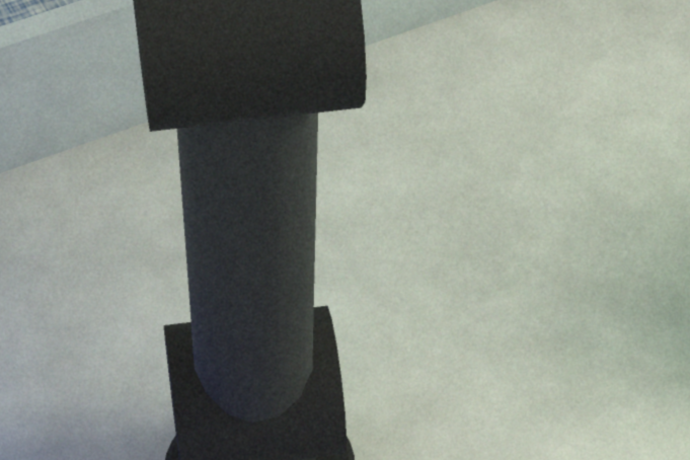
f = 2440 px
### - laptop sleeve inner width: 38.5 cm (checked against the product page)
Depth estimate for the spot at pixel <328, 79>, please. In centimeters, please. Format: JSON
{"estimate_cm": 107.2}

